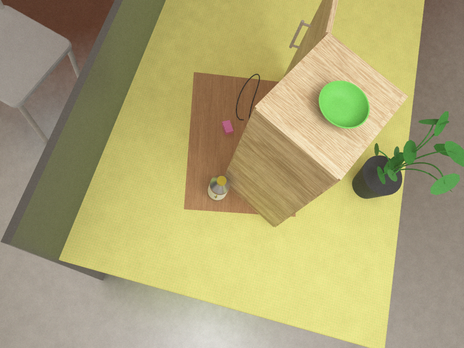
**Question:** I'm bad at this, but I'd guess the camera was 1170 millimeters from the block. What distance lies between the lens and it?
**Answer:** About 1421 millimeters.

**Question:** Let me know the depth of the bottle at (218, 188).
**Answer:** The camera is 1245 millimeters from the bottle at (218, 188).

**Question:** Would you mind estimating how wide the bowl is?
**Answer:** That'd be about 118 millimeters.

